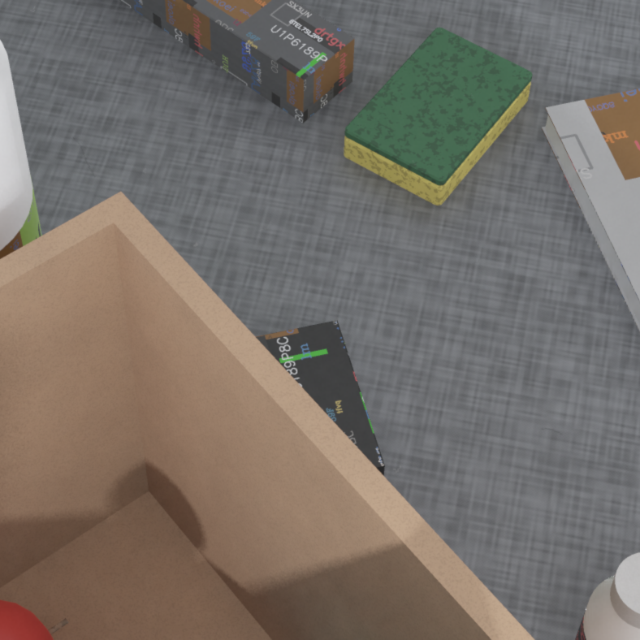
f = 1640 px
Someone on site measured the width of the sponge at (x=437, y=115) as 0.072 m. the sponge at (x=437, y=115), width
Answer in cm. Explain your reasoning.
Real size ≈ 7.2 cm (your figure)
So the width is 7.2 cm.
